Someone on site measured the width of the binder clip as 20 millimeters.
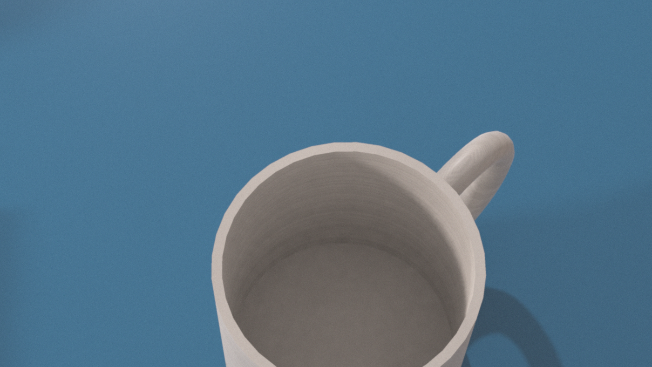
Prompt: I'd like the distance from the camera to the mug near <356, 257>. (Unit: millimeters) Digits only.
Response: 501

